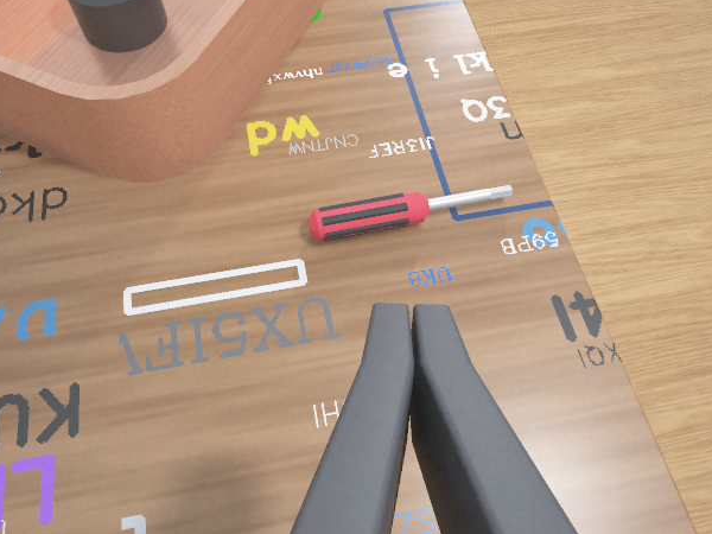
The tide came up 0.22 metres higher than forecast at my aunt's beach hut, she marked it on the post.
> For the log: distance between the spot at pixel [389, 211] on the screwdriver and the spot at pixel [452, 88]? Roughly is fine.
The distance is about 0.09 metres.
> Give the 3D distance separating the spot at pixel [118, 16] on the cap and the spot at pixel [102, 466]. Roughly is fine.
roughly 0.2 metres
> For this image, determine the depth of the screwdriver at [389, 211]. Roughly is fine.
Roughly 0.24 metres.
